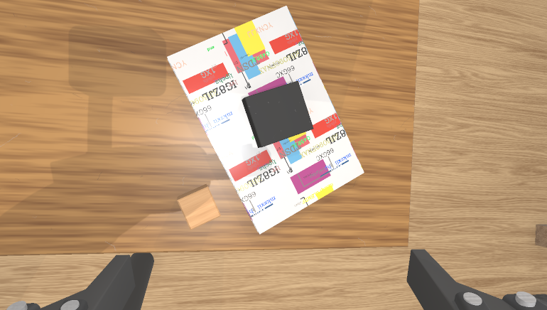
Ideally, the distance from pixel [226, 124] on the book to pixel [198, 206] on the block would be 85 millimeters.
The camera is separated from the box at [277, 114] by 401 millimeters.
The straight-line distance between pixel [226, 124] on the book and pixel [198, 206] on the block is 105 millimeters.
